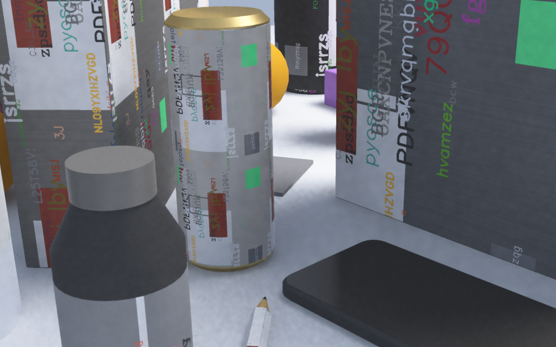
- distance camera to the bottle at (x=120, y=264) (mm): 241
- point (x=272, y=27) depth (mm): 1188
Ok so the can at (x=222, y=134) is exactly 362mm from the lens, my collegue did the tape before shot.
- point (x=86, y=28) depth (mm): 353
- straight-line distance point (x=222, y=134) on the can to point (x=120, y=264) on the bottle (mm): 133
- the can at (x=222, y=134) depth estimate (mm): 362
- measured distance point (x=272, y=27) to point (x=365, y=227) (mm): 793
